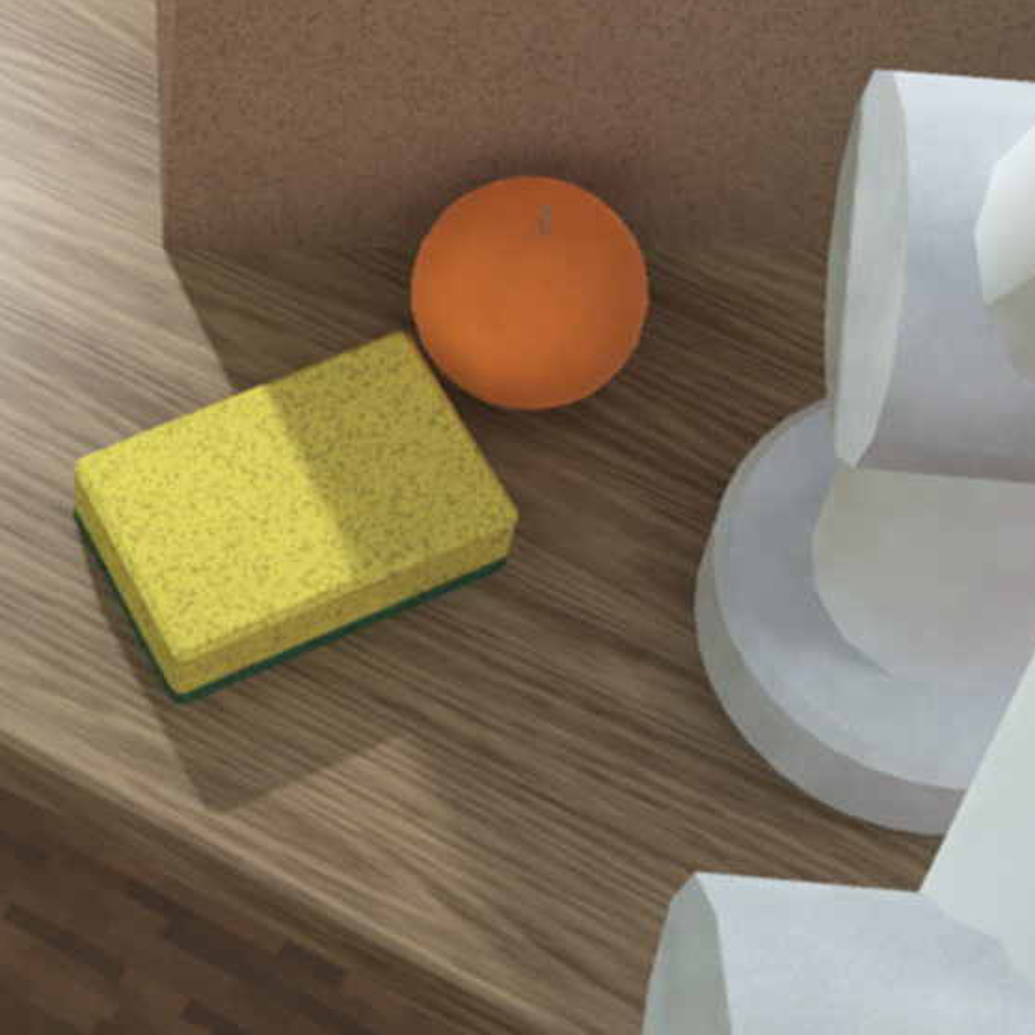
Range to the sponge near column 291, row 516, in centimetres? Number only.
82.1
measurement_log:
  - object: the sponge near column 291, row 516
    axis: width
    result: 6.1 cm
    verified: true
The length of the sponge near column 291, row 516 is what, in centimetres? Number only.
9.1
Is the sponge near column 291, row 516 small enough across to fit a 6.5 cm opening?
Yes
